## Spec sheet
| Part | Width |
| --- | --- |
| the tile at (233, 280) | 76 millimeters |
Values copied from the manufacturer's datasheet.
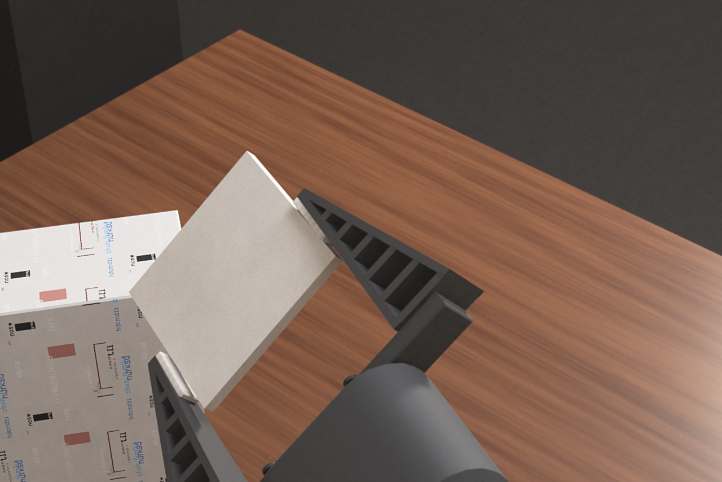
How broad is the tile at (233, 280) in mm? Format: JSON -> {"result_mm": 76}
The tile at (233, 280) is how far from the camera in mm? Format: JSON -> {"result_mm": 562}
